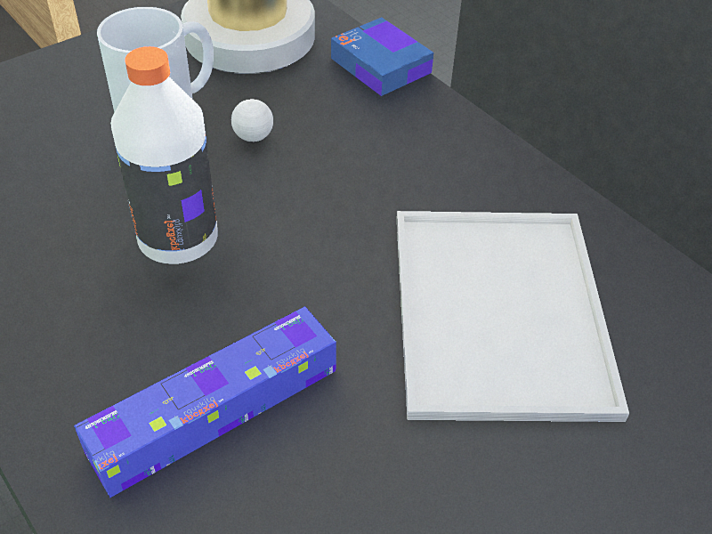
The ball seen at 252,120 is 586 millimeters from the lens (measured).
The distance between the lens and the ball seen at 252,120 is 586 millimeters.
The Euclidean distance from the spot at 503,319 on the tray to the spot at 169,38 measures 294 millimeters.
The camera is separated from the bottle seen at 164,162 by 468 millimeters.
